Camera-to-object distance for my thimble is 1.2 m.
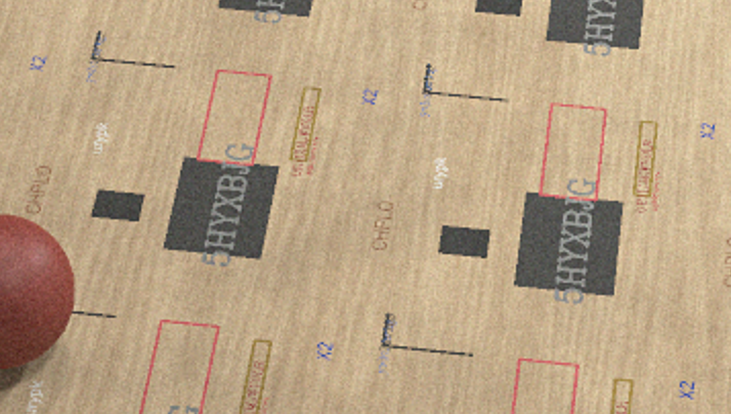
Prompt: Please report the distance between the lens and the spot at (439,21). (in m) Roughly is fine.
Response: 1.8 m

